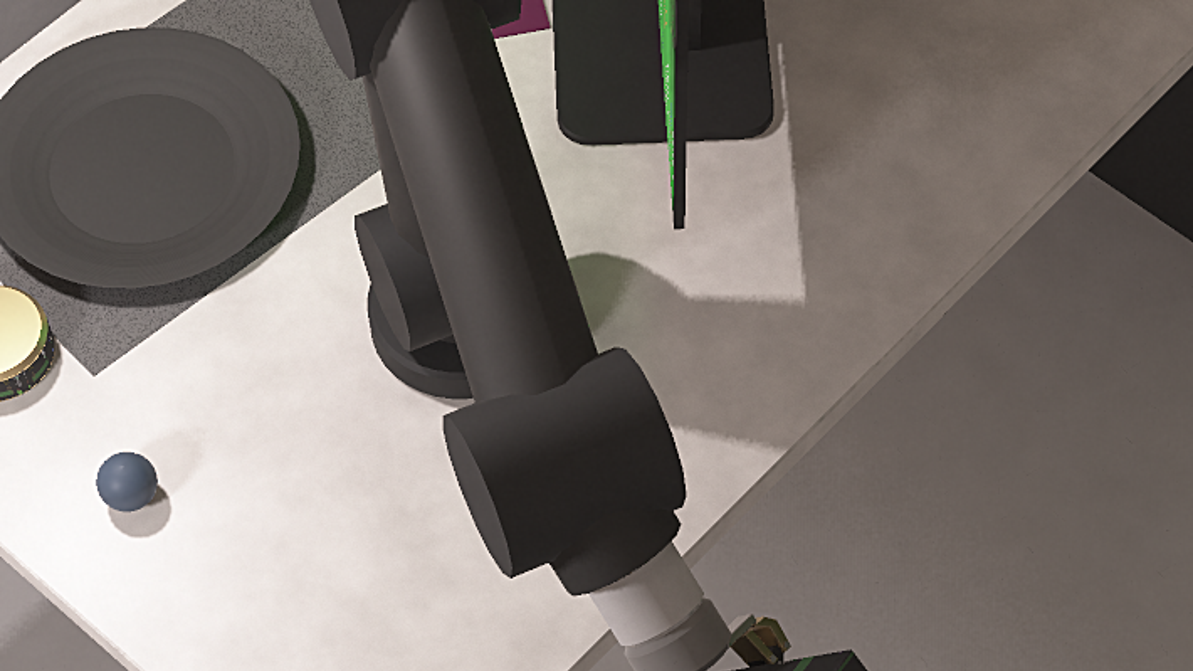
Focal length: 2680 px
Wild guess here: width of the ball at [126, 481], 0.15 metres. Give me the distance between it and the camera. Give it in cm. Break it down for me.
True size ≈ 4.2 cm
Edges: (96, 481), (157, 481)
Size in the image = 157 − 96 = 61 px
Distance = focal length × true size / size in the image = 2680 × 4.2 / 61 = 184.5 cm
